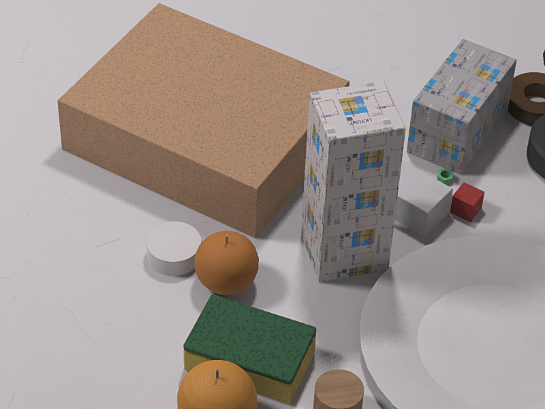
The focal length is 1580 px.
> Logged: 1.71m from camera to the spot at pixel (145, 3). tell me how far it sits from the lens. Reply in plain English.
It's 1.71m, as stated.
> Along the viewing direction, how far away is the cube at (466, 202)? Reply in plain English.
That's 1.48m.
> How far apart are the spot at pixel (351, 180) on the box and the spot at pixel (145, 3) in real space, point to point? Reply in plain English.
Straight line: 0.46m.
